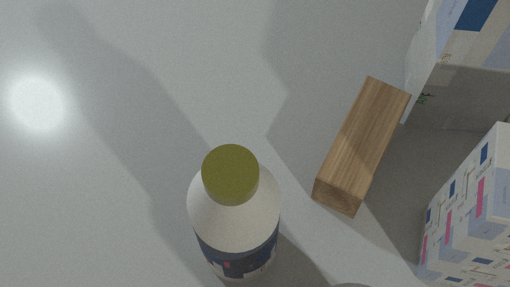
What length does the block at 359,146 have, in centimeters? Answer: 10.2
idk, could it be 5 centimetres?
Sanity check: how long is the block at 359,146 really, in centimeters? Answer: 10.2
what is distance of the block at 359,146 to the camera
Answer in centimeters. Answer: 44.2
